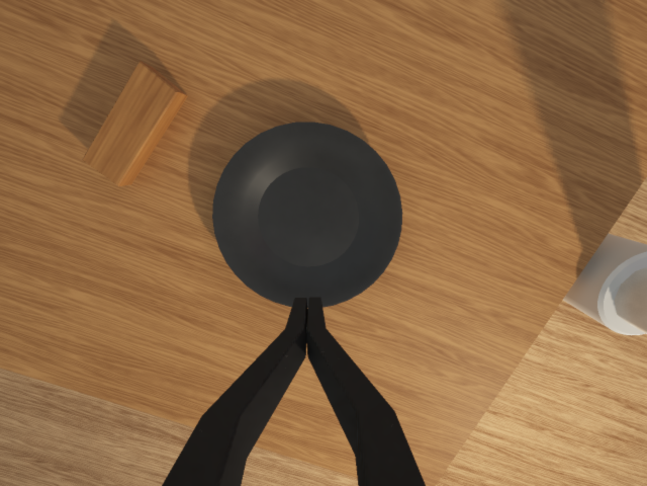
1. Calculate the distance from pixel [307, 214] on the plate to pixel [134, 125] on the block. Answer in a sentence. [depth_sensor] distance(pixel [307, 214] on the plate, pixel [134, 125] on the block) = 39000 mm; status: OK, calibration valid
That 39000 mm doesn't fit this picture. I'd estimate 160 mm.
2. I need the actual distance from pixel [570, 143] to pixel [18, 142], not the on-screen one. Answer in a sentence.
It's about 493 mm.
